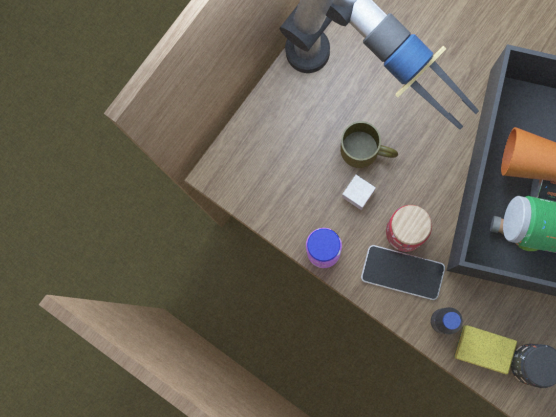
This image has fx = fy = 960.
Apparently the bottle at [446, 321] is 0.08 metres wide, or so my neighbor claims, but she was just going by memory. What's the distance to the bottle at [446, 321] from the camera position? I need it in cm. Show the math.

Real size ≈ 4.6 cm
Edges: (446, 307), (446, 333)
Size in the image = 333 - 307 = 26 px
Depth = focal length · real size / size in the image = 960 · 4.6 / 26 = 169.8 cm
